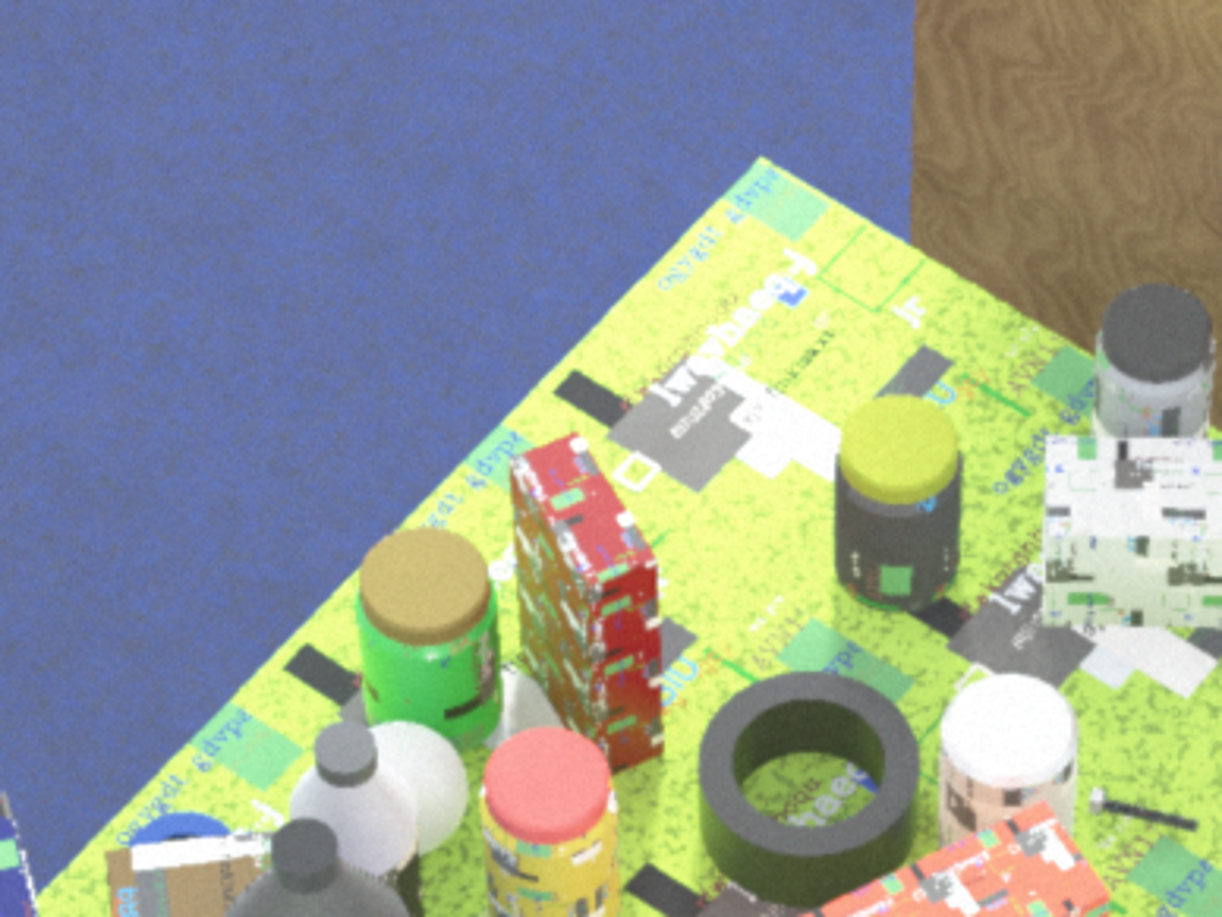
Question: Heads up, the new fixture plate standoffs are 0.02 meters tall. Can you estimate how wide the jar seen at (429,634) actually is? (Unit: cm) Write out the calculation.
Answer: Depth ≈ 318.9 cm
Endpoints: (361, 646), (499, 636)
Span in the image = sqrt((499 - 361)^2 + (646 - 636)^2) = 138 px
Focal length ≈ 6520 px
Physical span = depth * span in the image / focal length = 318.9 * 138 / 6520 = 6.7 cm
